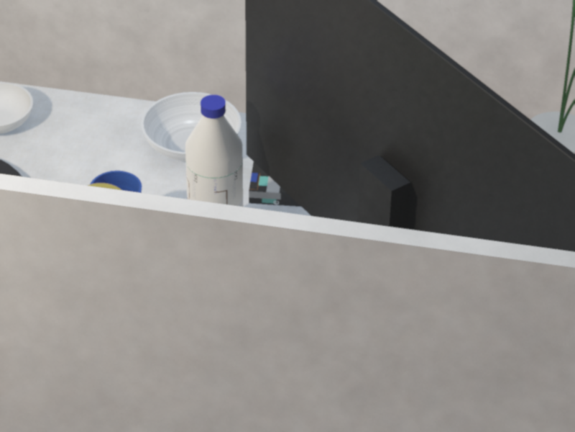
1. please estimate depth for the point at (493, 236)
Depth: 5.6 ft.
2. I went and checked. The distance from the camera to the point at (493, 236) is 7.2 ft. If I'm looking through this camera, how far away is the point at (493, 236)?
Depth: 7.2 ft.
